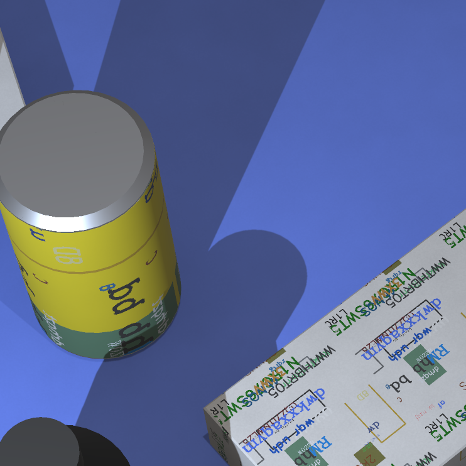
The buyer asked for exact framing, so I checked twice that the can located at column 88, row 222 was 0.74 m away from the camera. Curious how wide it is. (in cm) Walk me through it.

Distance ≈ 74.0 cm (your figure)
Endpoints: (12, 246), (165, 202)
Apparent size = sqrt((165 - 12)^2 + (246 - 202)^2) = 159 px
Focal length ≈ 2200 px
Physical size = distance * apparent size / focal length = 74.0 * 159 / 2200 = 5.3 cm
